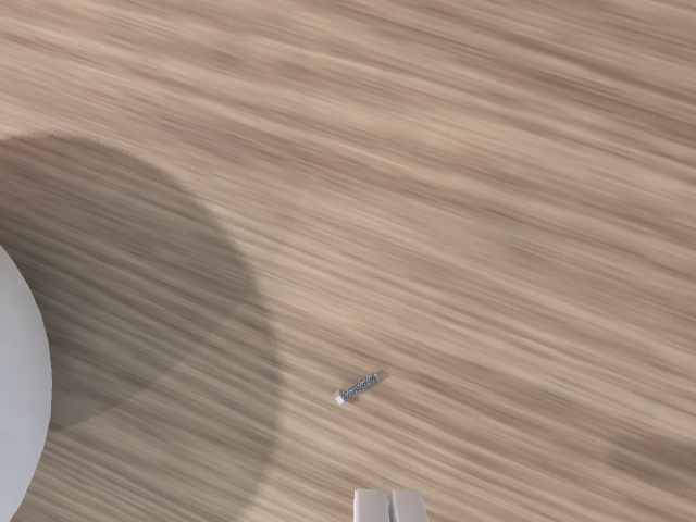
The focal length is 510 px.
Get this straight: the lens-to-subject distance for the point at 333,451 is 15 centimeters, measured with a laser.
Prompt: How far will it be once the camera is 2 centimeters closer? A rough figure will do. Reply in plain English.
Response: That would be 13 centimeters.

